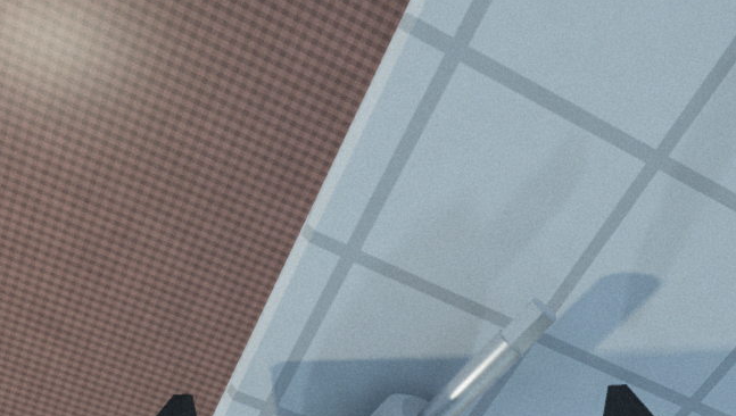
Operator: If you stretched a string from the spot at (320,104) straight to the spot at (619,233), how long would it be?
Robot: 80.3 centimeters
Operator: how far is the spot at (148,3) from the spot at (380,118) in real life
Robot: 86.7 centimeters
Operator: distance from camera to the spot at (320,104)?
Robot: 87.7 centimeters
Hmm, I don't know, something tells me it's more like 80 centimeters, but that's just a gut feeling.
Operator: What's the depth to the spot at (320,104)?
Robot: 87.7 centimeters
